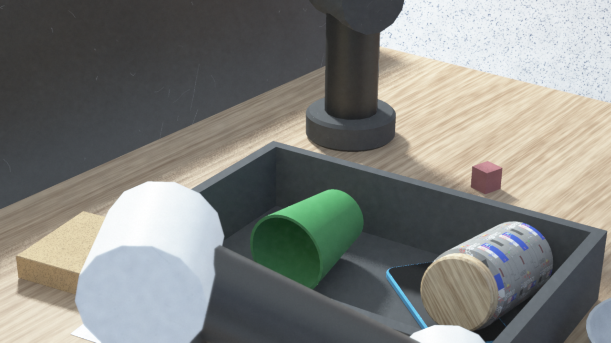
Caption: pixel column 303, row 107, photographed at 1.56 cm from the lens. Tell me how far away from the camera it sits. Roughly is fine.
It looks closer to 1.56 metres, so I'd double-check that 1.56 cm.

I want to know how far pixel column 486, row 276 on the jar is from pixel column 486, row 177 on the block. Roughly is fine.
0.36 metres

